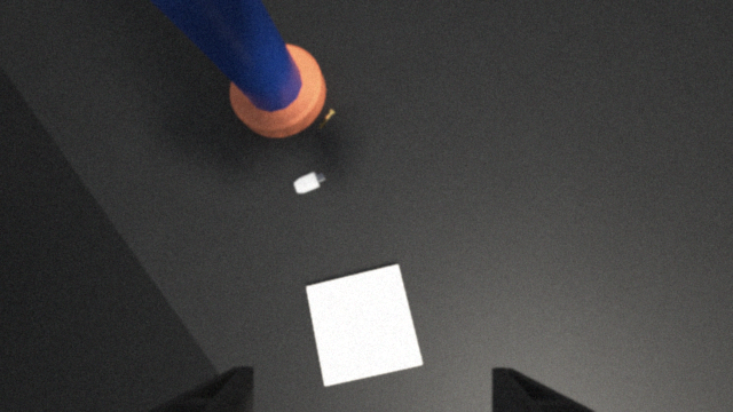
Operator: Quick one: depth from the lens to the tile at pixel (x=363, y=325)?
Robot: It's roughly 0.333 m from the lens.
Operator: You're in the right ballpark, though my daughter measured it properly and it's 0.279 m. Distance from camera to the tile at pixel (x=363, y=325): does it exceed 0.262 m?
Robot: yep
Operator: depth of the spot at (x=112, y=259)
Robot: That's 1.061 m.
